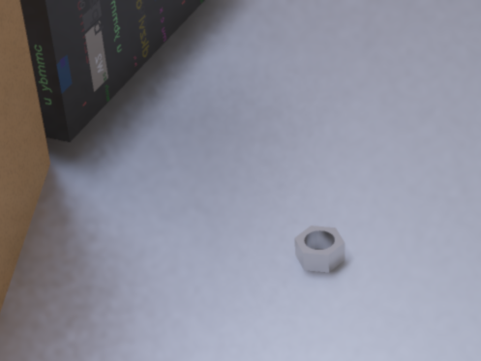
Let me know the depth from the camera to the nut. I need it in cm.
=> 38.7 centimeters.
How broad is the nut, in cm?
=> 1.4 centimeters.
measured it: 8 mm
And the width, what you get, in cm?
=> 0.8 centimeters.
